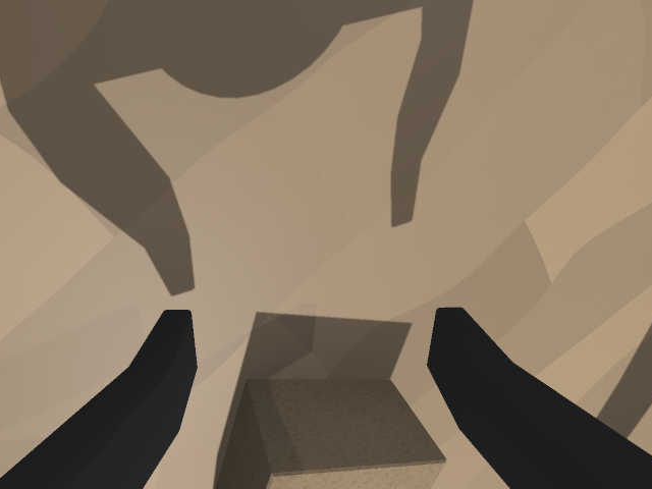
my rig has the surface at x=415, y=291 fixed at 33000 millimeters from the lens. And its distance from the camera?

It looks closer to 181 millimeters, so I'd double-check that 33000 millimeters.

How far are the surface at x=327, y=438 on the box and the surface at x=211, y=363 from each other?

Approximately 53 millimeters

